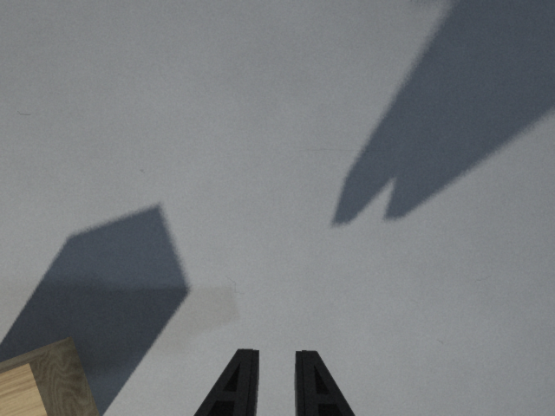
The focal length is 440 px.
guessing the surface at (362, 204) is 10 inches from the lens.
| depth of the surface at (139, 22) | 7.2 inches. |
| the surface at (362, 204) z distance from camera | 7.3 inches. |
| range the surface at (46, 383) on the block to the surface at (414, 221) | 6 inches. |
